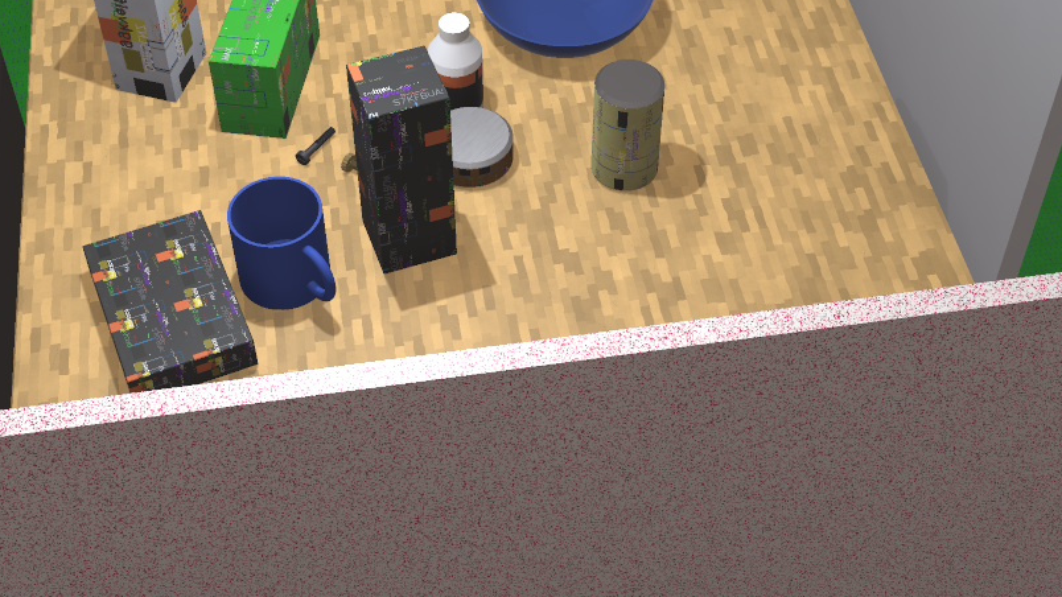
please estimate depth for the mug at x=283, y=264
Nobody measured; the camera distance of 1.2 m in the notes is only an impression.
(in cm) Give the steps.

Physical size ≈ 8.2 cm
Endpoints: (234, 250), (325, 235)
Size in pixels = √((325 − 234)² + (250 − 235)²) = 92 px
Focal length ≈ 1690 px
Distance = focal length × physical size / size in pixels = 1690 × 8.2 / 92 = 150.6 cm
